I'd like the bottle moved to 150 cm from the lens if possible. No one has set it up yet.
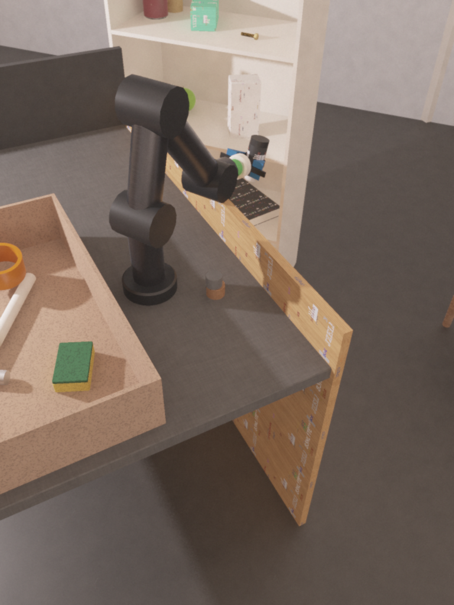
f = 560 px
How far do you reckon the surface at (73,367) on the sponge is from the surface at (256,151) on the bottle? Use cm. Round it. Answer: About 71 cm
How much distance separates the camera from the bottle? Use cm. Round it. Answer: About 138 cm
